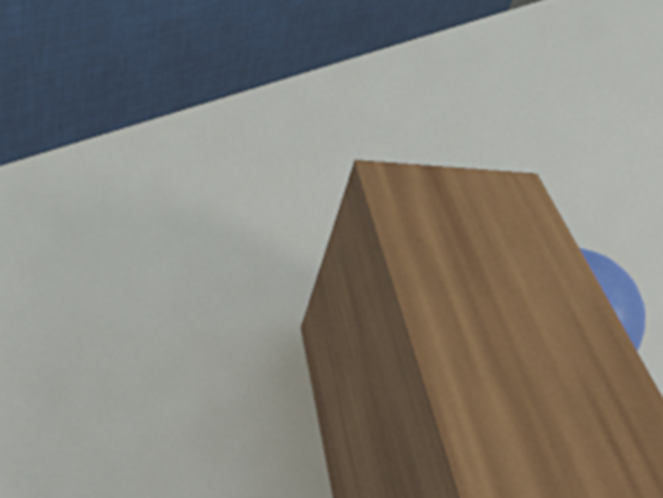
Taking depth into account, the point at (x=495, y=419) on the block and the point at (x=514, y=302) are 36 millimetres apart.
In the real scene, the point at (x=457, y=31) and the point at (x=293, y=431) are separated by 277 millimetres, point to point.
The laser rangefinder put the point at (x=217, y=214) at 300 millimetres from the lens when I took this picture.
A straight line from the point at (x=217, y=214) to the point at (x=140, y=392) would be 84 millimetres long.
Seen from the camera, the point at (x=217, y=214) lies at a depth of 300 millimetres.
